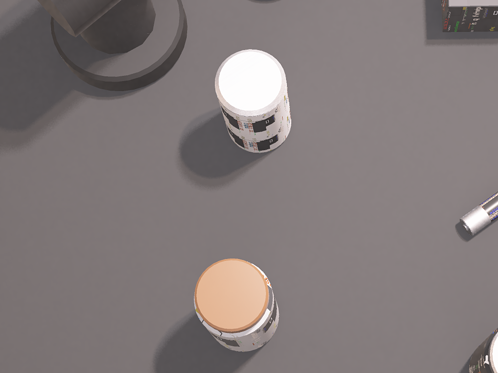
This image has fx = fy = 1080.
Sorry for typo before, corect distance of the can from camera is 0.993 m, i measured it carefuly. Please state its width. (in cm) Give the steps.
Distance = 99.3 cm (from the question)
Endpoints: (222, 111), (287, 91)
Size in the image = sqrt((287 - 222)^2 + (111 - 91)^2) = 68 px
True size = distance * size in the image / focal length = 99.3 * 68 / 1080 = 6.3 cm
